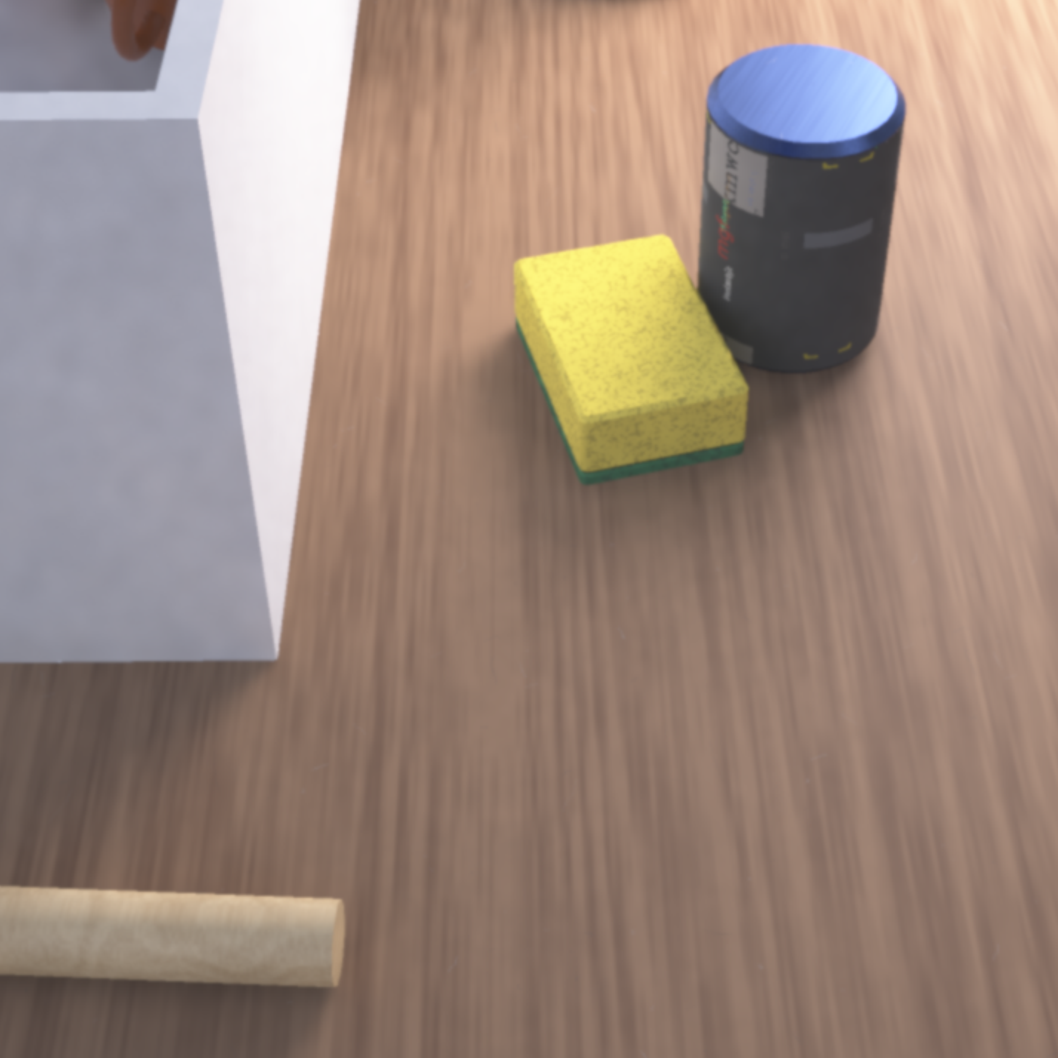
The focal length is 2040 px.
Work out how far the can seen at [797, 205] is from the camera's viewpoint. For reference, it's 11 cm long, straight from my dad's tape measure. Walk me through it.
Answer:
Physical size = 11.0 cm, as given
Endpoints: (773, 370), (813, 45)
Size in the image = sqrt((813 - 773)**2 + (370 - 45)**2) = 327 px
Distance = focal length * physical size / size in the image = 2040 * 11.0 / 327 = 68.6 cm
